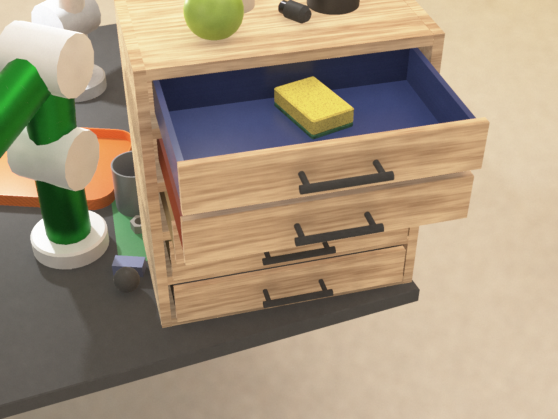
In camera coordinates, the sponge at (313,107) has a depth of 112.3 cm.
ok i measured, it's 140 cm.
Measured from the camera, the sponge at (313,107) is 140 cm away.
